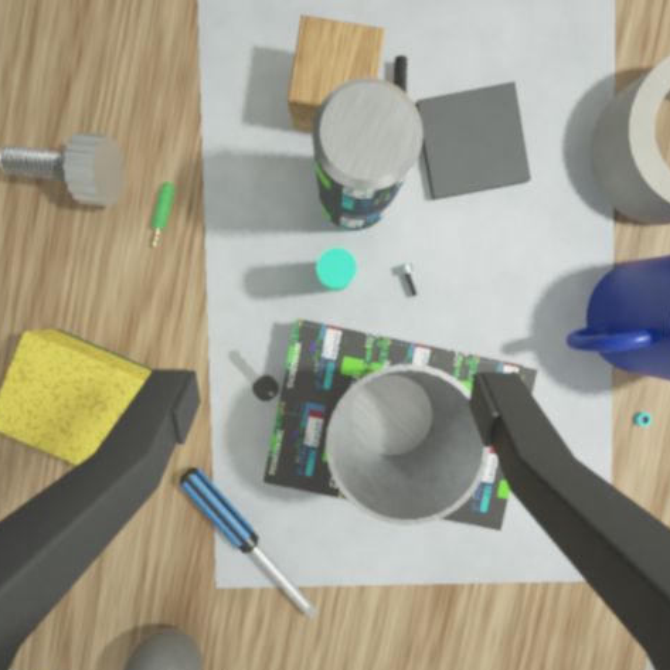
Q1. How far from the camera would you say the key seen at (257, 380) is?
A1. 14.4 inches

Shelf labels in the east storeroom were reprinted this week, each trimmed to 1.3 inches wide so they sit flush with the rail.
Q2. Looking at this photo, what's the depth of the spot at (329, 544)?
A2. 14.8 inches

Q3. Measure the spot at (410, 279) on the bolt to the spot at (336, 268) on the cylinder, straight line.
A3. 3.5 inches

